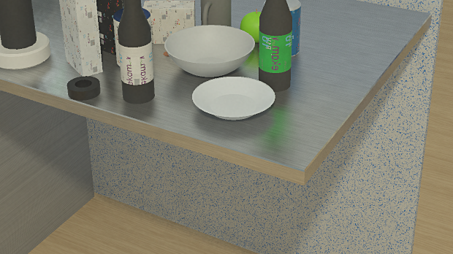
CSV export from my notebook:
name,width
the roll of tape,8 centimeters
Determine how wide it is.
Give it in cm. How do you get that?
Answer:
Real size ≈ 8.0 cm (as stated)
No estimate is needed, so the answer is 8.0 cm.
